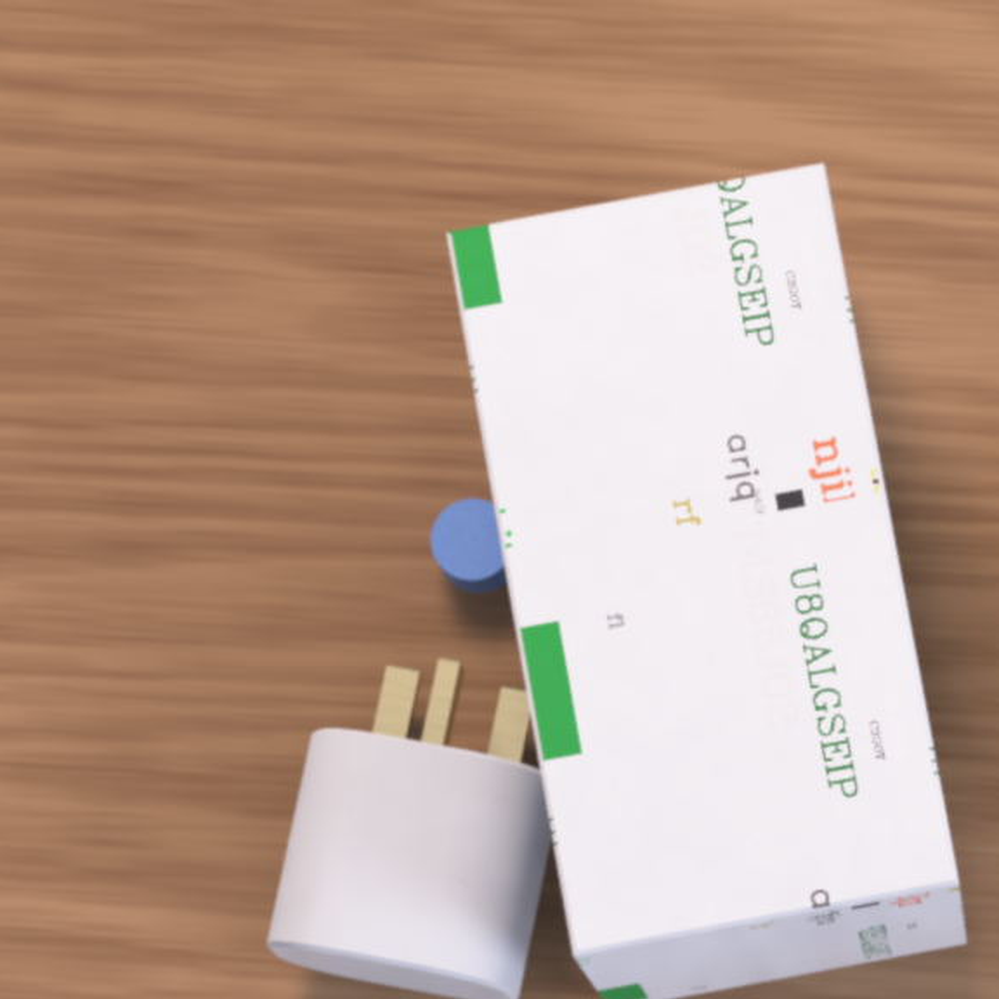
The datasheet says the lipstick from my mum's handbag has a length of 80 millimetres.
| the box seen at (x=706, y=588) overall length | 146 millimetres. |
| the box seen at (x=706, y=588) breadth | 68 millimetres. |
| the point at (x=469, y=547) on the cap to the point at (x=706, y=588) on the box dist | 87 millimetres. |
